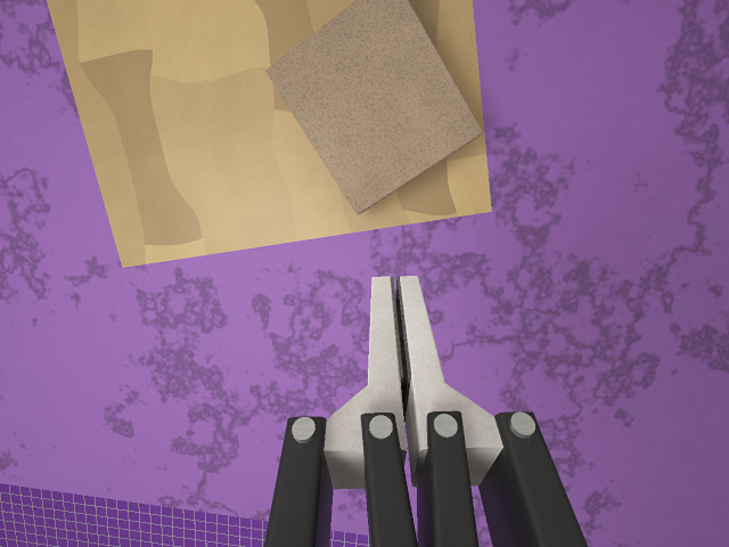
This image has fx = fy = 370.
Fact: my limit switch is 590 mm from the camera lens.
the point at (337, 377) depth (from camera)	314 mm
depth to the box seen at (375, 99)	234 mm
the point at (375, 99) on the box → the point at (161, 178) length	181 mm
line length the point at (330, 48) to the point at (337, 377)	245 mm
